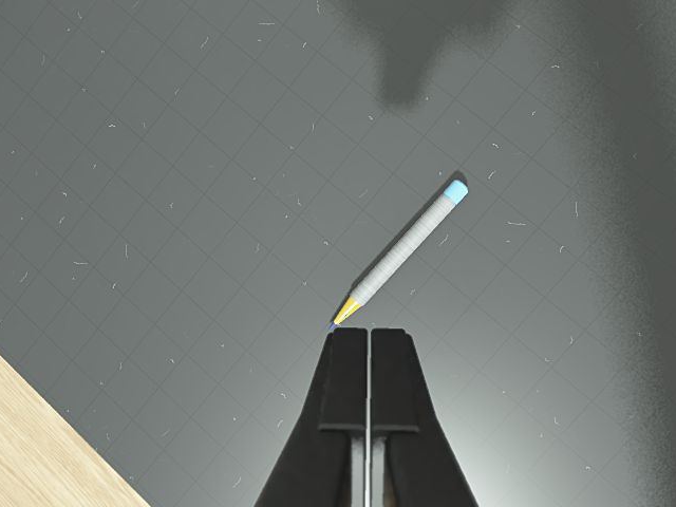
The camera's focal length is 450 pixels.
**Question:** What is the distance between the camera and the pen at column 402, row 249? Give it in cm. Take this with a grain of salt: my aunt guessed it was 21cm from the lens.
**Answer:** about 23.6cm

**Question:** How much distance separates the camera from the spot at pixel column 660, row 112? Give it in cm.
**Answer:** about 22.3cm

